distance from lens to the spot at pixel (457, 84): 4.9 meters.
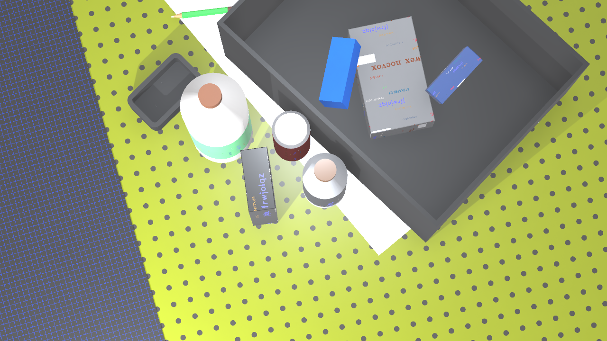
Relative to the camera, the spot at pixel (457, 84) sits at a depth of 4.9 meters.
